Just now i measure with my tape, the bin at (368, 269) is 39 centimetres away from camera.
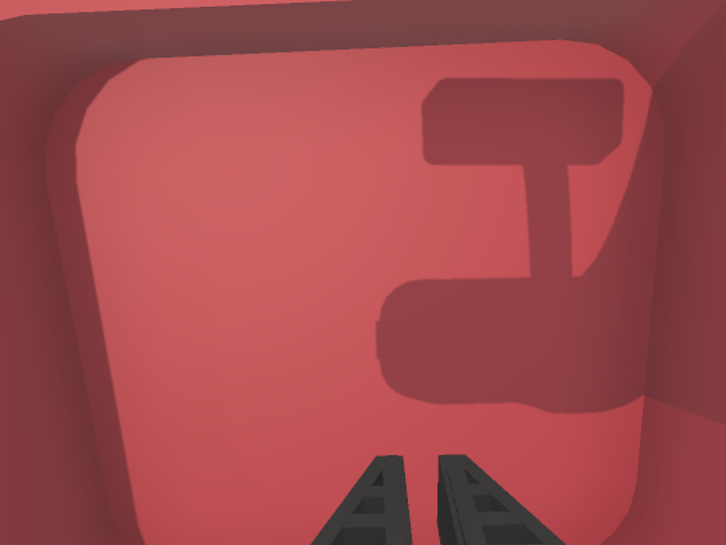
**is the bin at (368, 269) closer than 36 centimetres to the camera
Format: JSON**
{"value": false}

